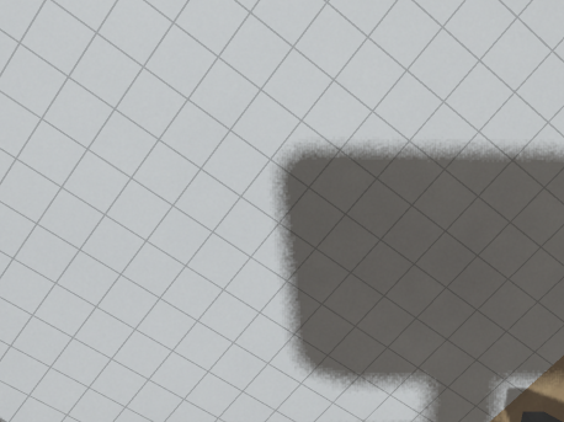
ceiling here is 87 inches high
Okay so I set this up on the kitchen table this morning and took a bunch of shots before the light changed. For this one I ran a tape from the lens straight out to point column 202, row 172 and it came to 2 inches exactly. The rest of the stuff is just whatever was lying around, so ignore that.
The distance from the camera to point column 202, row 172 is 2 inches.
